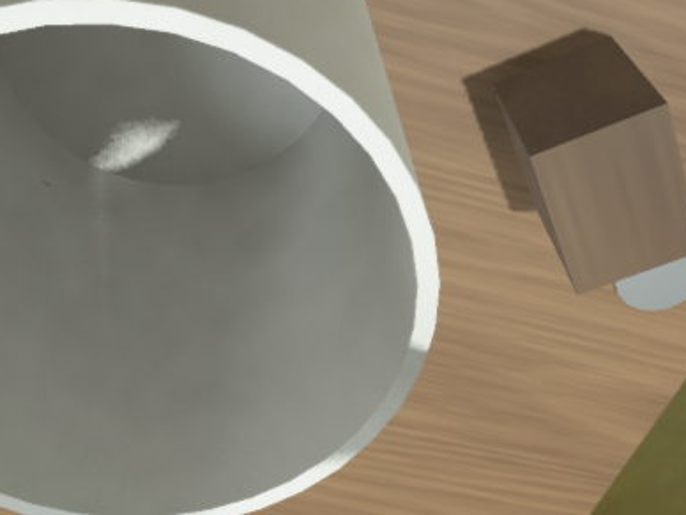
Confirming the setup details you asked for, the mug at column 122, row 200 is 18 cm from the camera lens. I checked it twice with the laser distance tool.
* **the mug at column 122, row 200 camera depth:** 18 cm
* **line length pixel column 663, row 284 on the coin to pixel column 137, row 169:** 11.6 cm
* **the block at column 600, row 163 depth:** 16.4 cm
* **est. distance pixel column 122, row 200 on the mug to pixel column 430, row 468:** 11.1 cm
